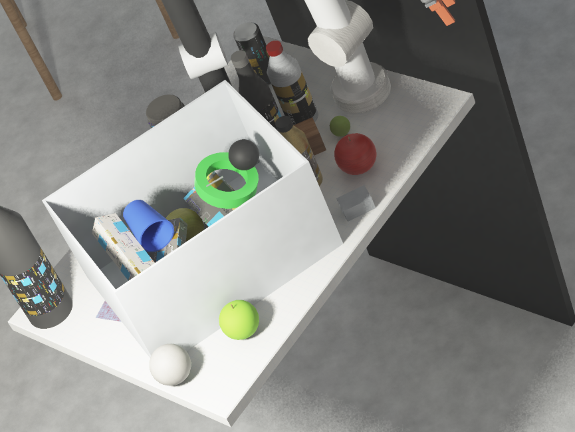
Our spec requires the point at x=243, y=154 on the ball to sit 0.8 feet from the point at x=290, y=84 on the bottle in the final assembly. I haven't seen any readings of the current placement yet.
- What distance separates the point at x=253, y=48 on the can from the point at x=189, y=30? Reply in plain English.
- The segment joining the point at x=253, y=48 on the can and the point at x=189, y=30 has a length of 0.7 feet.
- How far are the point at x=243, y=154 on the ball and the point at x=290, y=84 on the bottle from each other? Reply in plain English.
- Measured in 3D, the distance from the point at x=243, y=154 on the ball to the point at x=290, y=84 on the bottle is 0.7 feet.
